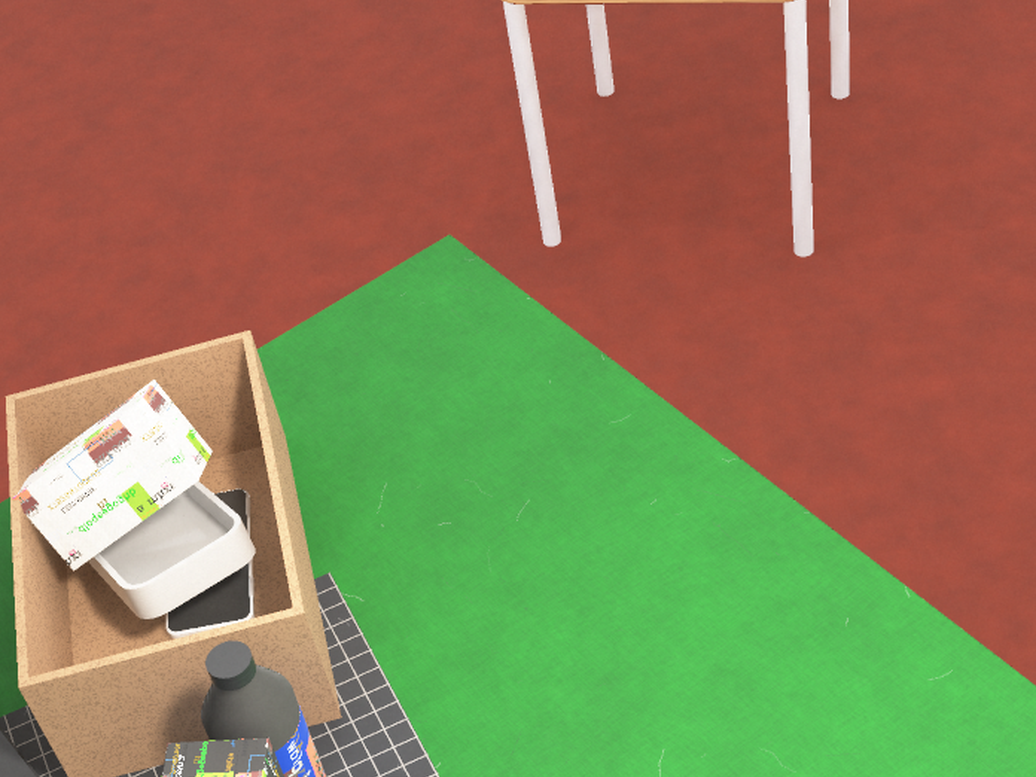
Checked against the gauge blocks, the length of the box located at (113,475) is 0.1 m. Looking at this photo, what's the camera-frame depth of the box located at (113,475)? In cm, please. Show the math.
Actual size ~ 10.0 cm (as stated)
Opposite edges: (40, 531), (187, 421)
Size in the image = sqrt((187 - 40)**2 + (531 - 421)**2) = 184 px
Focal length ~ 1850 px
Distance = focal length * actual size / size in the image = 1850 * 10.0 / 184 = 100.5 cm
